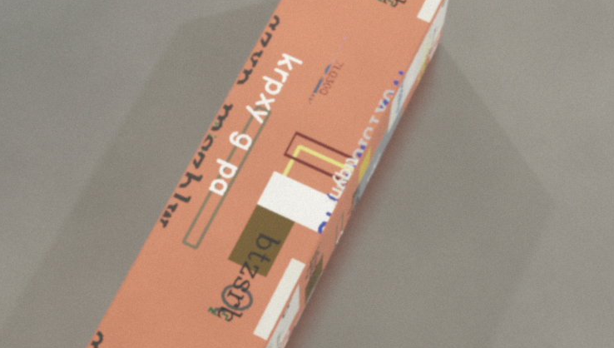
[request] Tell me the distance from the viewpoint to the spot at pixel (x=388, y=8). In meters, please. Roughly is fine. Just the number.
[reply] 0.46
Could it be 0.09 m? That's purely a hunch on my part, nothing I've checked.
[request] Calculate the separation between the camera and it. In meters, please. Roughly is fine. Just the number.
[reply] 0.46
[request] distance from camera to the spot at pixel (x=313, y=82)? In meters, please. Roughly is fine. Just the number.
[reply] 0.45
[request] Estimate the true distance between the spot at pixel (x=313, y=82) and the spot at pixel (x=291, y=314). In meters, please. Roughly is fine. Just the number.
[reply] 0.07
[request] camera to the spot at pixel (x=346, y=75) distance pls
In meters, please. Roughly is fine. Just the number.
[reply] 0.45
